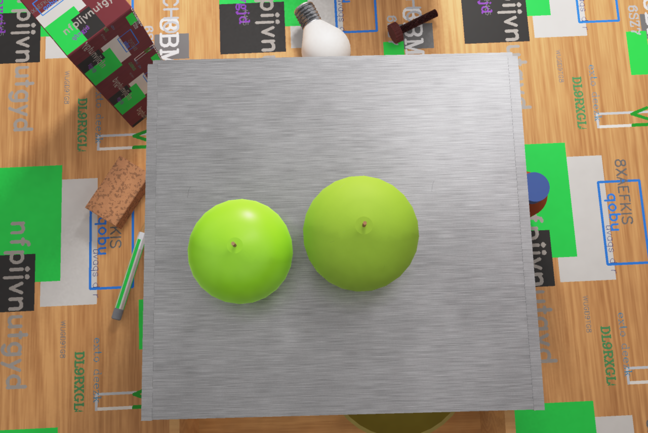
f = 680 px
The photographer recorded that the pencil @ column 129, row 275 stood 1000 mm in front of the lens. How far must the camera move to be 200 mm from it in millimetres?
800 mm

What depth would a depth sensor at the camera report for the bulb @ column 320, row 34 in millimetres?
1001 mm

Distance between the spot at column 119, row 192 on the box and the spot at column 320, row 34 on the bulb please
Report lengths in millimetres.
377 mm

